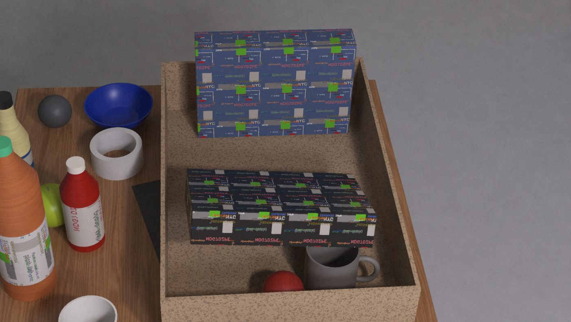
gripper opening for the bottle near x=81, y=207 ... 0.06 m
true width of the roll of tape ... 0.1 m
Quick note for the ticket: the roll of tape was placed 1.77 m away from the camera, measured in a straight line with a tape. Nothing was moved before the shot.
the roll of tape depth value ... 1.77 m
